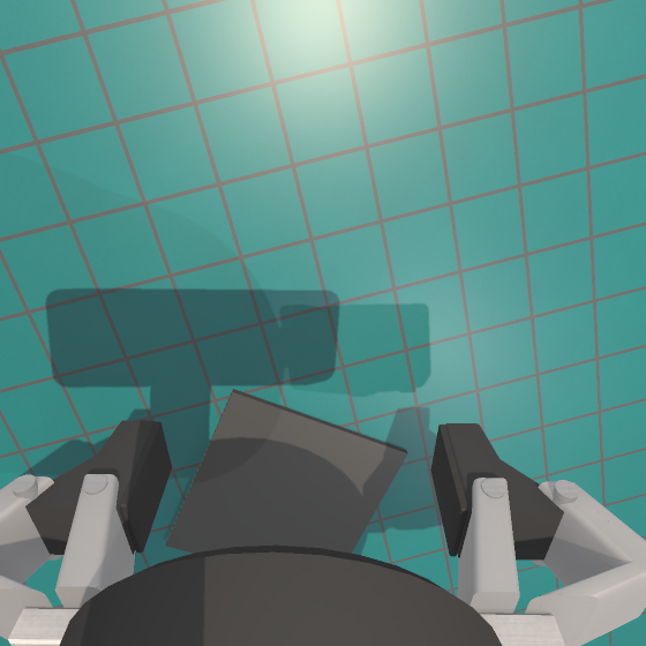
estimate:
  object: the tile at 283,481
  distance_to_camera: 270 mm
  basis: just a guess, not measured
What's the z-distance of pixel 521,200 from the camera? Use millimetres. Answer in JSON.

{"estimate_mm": 136}

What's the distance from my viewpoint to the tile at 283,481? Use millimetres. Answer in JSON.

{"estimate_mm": 155}

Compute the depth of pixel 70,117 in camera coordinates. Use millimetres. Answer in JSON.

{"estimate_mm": 118}

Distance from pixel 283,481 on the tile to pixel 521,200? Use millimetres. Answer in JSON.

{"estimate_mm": 110}

